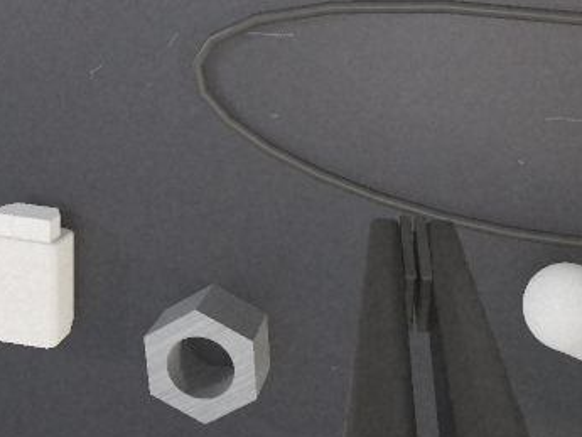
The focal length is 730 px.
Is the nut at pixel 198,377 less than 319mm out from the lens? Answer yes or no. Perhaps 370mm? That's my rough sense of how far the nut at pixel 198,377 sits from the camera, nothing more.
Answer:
yes
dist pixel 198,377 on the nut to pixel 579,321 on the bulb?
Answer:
In the real scene, pixel 198,377 on the nut and pixel 579,321 on the bulb are separated by 137mm, point to point.
